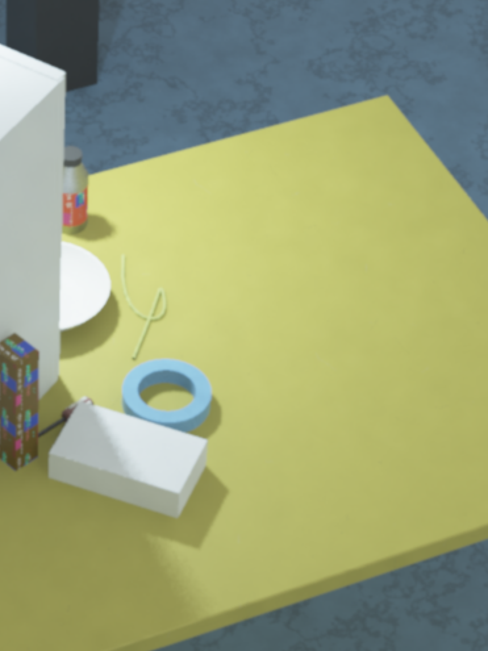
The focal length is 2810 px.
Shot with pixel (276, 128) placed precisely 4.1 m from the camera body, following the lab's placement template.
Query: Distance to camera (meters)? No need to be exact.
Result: 4.1 m
